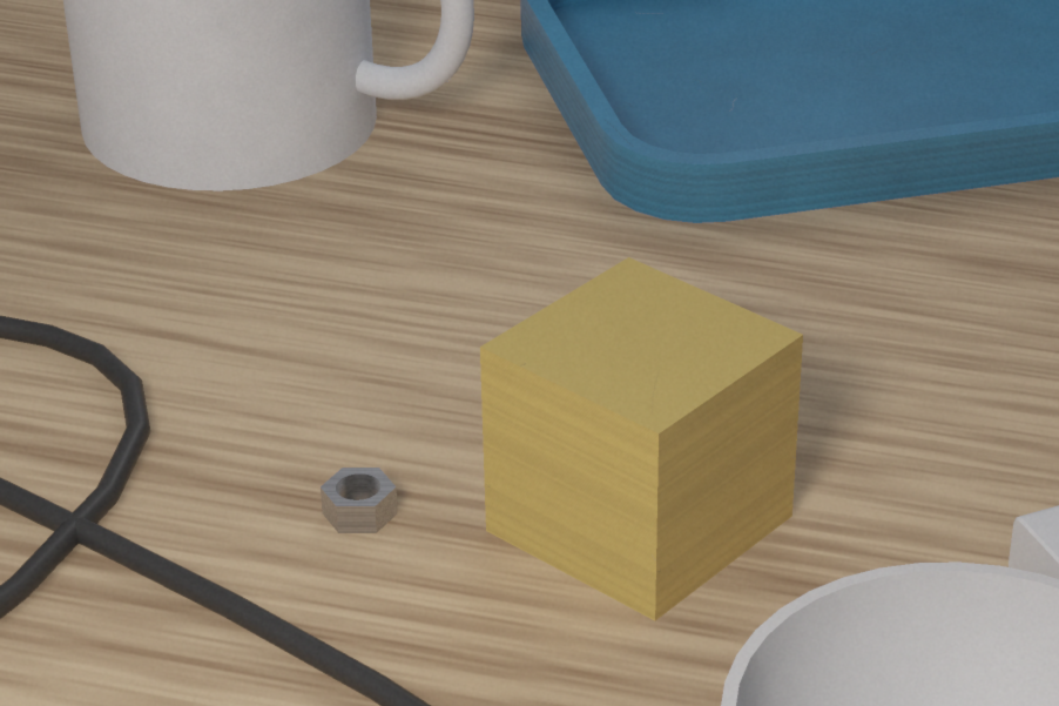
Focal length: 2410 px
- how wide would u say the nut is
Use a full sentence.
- The physical width of the nut comes out to 0.018 m.
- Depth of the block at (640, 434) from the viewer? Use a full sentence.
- The block at (640, 434) sits 0.539 m from the camera.
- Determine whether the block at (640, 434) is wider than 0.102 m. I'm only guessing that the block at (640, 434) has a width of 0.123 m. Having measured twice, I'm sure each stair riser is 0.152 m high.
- no
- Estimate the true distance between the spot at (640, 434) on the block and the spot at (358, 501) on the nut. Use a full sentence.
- Between the spot at (640, 434) on the block and the spot at (358, 501) on the nut, the distance is 0.087 m.
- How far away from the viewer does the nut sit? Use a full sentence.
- The camera sees the nut at a depth of 0.587 m.
